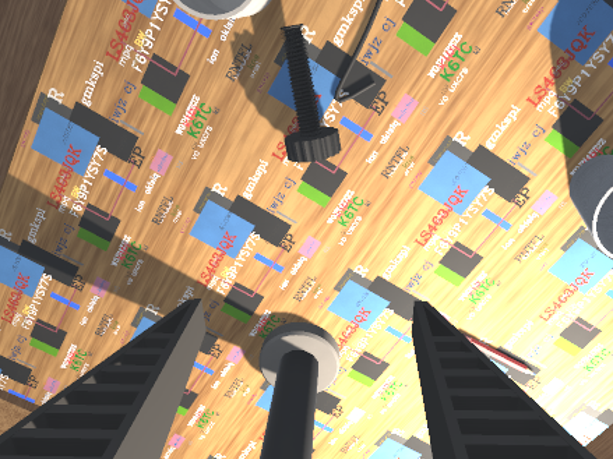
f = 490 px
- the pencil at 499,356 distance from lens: 53 centimeters
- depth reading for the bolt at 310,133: 42 centimeters
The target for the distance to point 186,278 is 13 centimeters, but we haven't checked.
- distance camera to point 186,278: 53 centimeters
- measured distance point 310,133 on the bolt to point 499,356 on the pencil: 32 centimeters
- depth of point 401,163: 46 centimeters
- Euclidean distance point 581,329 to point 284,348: 32 centimeters
